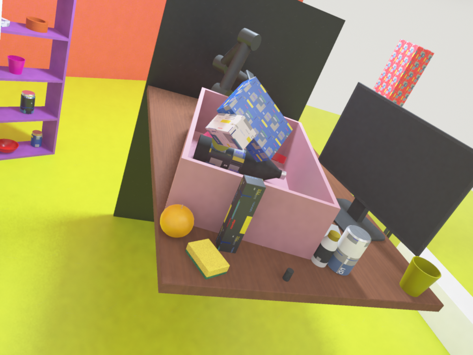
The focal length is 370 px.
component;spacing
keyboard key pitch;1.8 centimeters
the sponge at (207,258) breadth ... 6.1 centimeters.
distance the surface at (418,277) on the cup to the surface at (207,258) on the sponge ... 57.1 centimeters.
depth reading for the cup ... 95.7 centimeters.
